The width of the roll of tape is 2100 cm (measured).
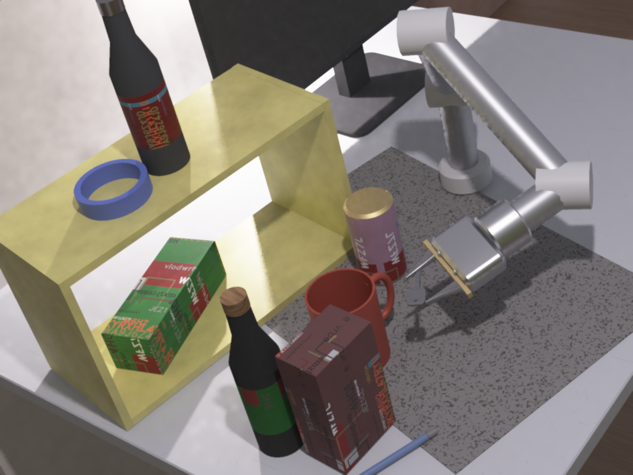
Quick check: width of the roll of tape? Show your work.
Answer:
2100 cm can't be right, so I'll go by the picture.
Depth ≈ 135.3 cm
Endpoints: (77, 203), (148, 176)
Size in the image = √((148 - 77)² + (203 - 176)²) = 76 px
Focal length ≈ 1130 px
Actual size = depth · size in the image / focal length = 135.3 · 76 / 1130 = 9.1 cm
